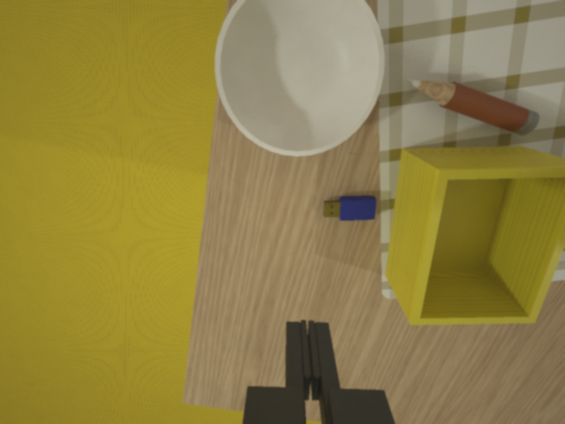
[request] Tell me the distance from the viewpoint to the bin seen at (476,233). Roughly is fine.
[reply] 24 centimeters.
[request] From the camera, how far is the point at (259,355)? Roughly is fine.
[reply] 29 centimeters.
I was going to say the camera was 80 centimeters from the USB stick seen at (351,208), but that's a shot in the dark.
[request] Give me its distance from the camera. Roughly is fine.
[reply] 22 centimeters.
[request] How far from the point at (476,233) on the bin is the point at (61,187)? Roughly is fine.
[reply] 117 centimeters.
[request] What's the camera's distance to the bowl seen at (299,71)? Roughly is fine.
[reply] 19 centimeters.
